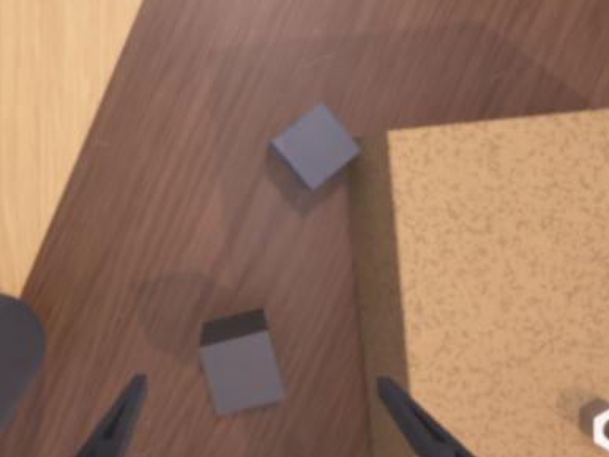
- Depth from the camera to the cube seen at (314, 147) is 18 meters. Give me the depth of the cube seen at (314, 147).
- 18 meters can't be right. It looks like about 0.23 meters.
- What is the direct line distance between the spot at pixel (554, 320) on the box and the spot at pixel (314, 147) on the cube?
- Approximately 0.12 meters
